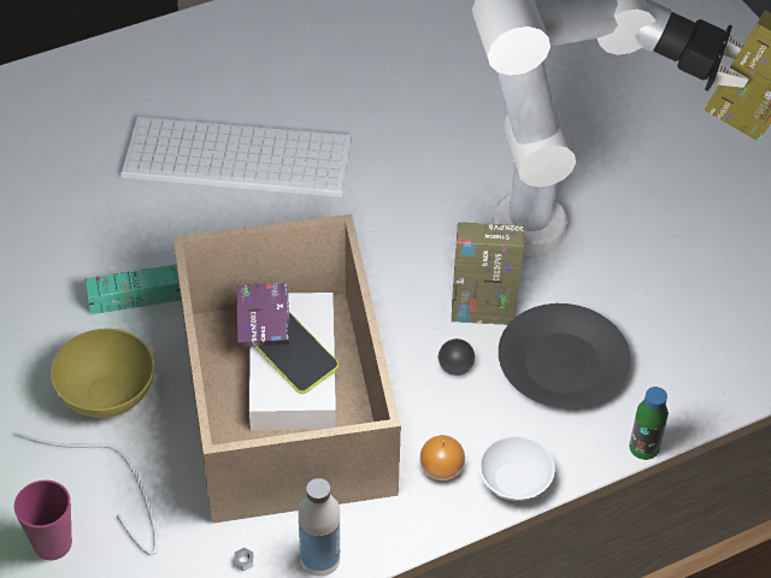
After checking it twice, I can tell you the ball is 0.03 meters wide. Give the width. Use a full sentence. The width of the ball is 0.03 meters.
